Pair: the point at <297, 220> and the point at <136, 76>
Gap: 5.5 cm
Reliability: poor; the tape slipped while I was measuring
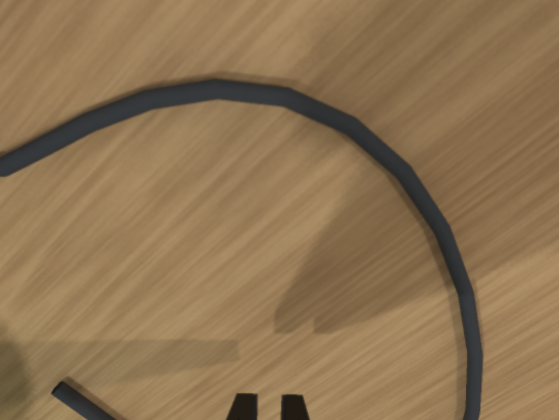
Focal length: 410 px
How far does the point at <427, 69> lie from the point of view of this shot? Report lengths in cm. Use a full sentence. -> In camera coordinates, the point at <427, 69> has a depth of 8.2 cm.
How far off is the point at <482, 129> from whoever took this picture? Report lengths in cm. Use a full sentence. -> The camera is separated from the point at <482, 129> by 8.7 cm.
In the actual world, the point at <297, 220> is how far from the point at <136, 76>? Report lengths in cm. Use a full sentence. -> The straight-line distance between the point at <297, 220> and the point at <136, 76> is 4.5 cm.
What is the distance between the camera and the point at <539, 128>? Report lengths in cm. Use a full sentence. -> The range from the camera to the point at <539, 128> is 8.7 cm.
